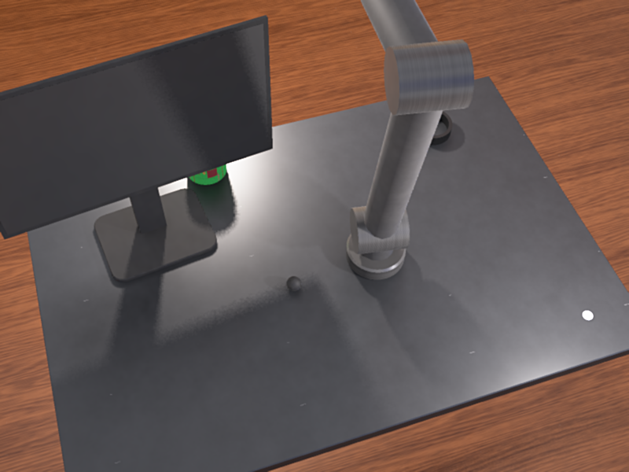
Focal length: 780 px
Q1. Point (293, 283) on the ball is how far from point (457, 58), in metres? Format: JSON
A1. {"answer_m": 0.645}

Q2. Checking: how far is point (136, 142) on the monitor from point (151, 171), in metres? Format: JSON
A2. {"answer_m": 0.088}

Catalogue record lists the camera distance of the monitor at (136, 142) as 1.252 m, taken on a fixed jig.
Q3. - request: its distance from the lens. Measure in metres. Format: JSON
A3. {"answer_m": 1.252}

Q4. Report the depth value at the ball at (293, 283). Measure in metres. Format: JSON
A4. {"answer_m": 1.384}

